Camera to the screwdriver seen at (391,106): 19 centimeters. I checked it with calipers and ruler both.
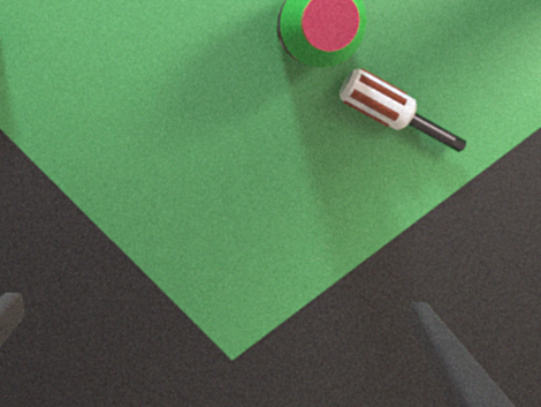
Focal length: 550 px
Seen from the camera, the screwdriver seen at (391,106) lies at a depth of 19 centimeters.
